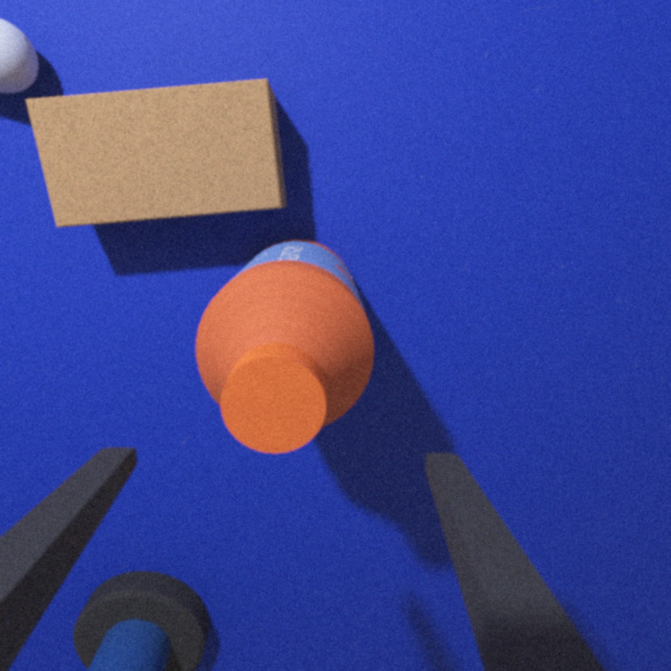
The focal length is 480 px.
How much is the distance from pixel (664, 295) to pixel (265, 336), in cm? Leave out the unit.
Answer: 26.4
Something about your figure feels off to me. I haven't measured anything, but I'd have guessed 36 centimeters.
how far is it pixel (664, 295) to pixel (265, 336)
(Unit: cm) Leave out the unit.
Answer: 26.4
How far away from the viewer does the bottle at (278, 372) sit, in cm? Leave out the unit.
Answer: 13.3
